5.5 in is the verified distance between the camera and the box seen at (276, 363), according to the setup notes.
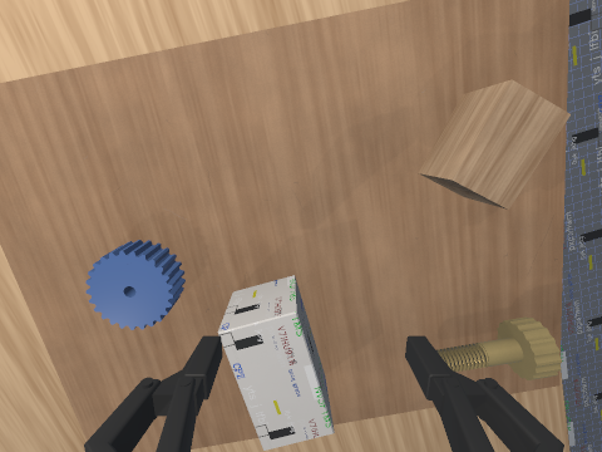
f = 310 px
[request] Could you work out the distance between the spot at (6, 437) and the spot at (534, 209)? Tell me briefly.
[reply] Straight line: 13.4 in.
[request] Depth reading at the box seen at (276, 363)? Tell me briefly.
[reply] That's 5.5 in.
